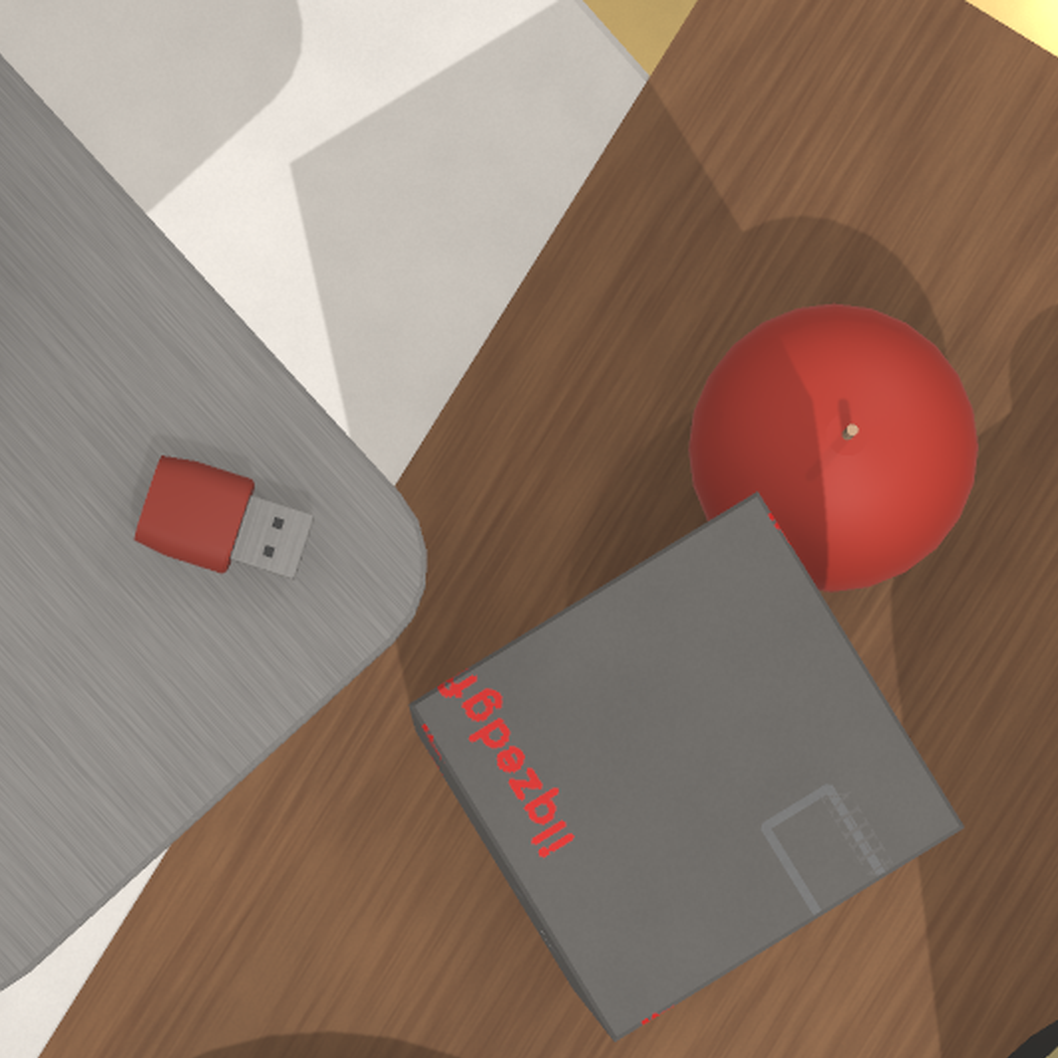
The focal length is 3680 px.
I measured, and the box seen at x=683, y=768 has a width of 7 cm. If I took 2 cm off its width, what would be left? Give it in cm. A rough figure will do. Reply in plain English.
That would be 5 cm.
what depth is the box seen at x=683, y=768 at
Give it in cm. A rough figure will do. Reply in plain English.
Seen from the camera, the box seen at x=683, y=768 lies at a depth of 62 cm.
